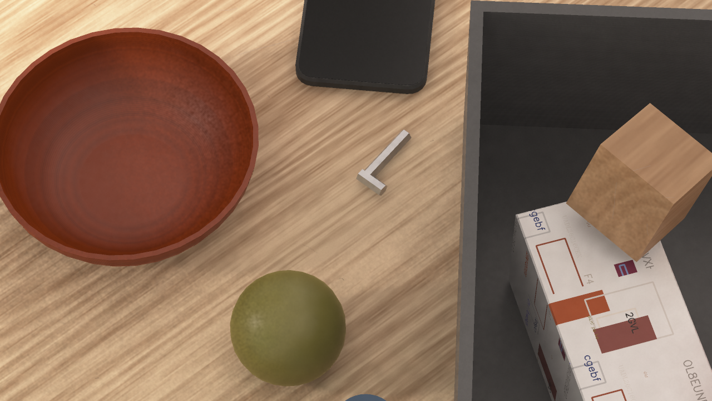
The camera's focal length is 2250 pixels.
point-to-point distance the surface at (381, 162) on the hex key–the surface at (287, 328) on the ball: 0.15 m
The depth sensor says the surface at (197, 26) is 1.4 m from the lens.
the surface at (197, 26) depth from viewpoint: 1.4 m
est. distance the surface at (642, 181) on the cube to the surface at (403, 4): 0.273 m
